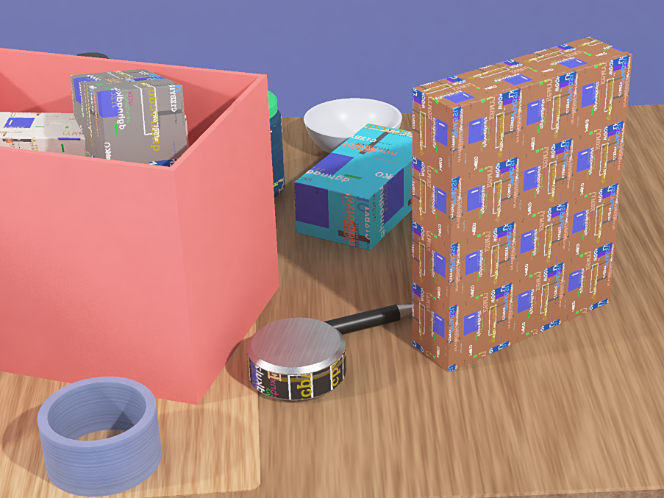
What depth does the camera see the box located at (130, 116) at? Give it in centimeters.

104 cm

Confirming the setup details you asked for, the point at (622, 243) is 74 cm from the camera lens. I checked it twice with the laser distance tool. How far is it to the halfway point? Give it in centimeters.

37 cm

